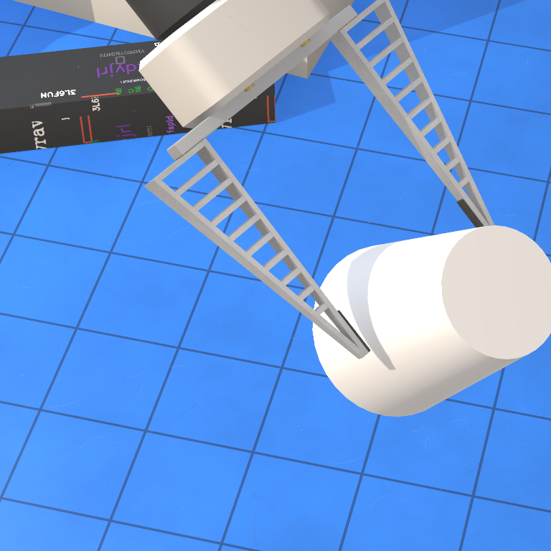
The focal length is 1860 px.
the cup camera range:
75 cm.
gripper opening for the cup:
7 cm.
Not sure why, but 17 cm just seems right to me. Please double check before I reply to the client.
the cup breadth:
7 cm.
